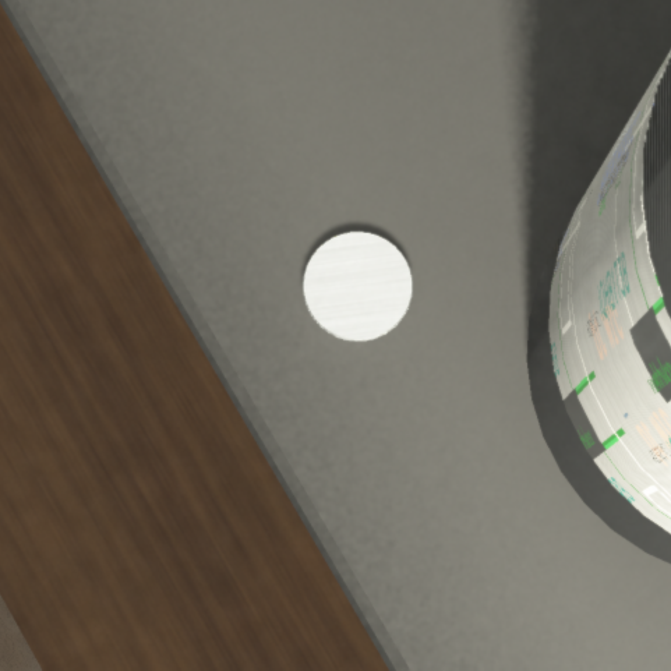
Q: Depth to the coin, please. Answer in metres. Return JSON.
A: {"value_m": 0.453}
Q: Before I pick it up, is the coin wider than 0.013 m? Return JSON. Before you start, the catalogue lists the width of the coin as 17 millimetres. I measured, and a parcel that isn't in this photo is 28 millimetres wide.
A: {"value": true}
